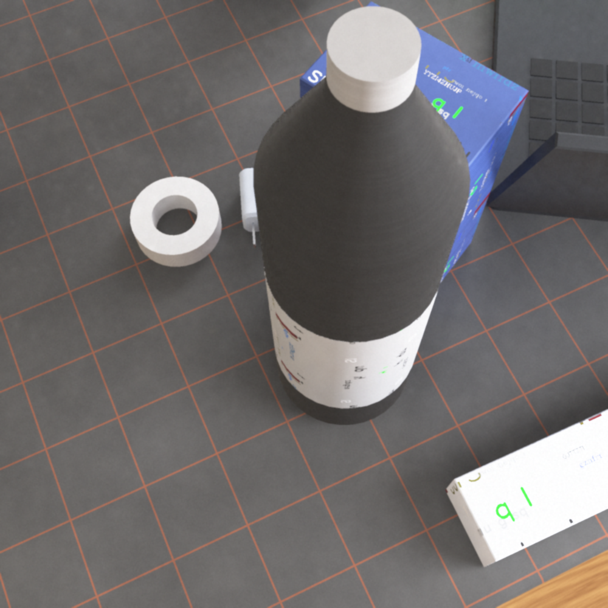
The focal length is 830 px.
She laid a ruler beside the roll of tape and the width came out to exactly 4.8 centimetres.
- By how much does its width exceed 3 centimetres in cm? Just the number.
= 1.8
